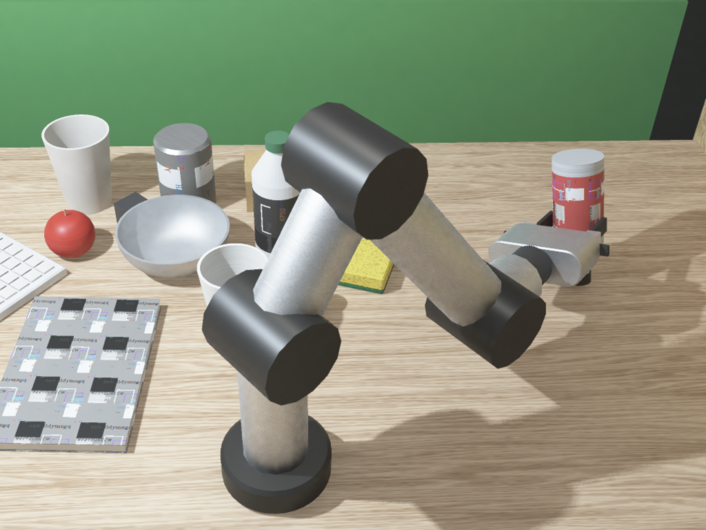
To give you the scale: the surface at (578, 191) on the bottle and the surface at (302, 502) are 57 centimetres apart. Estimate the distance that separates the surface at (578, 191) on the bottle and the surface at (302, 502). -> Straight line: 57 centimetres.
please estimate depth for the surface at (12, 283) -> The camera is 128.3 centimetres from the surface at (12, 283).
